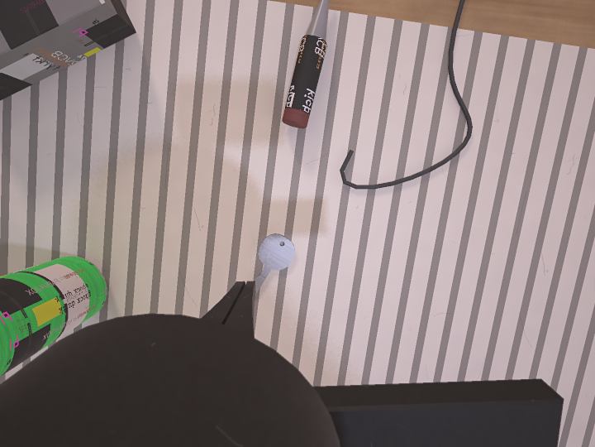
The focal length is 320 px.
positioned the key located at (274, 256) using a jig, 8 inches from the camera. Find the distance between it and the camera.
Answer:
8 inches
